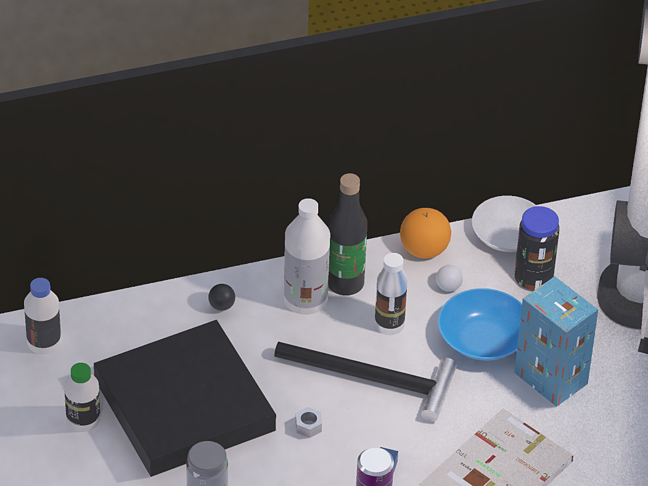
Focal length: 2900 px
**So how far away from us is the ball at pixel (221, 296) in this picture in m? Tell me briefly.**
It's about 4.54 m away.

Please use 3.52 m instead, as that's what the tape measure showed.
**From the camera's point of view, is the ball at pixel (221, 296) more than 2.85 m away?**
Yes

